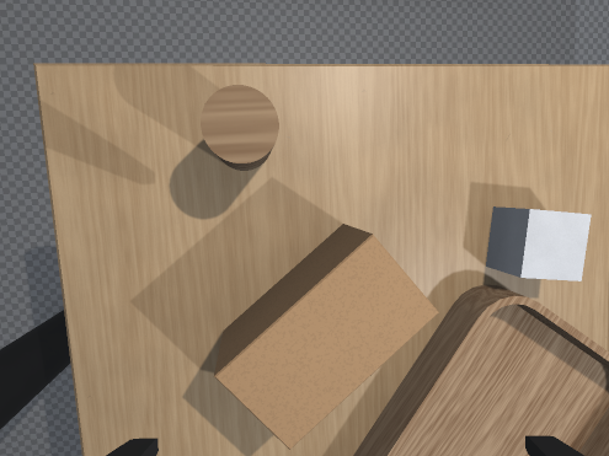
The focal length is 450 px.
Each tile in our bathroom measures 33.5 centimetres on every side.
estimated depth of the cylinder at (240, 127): 20.4 centimetres
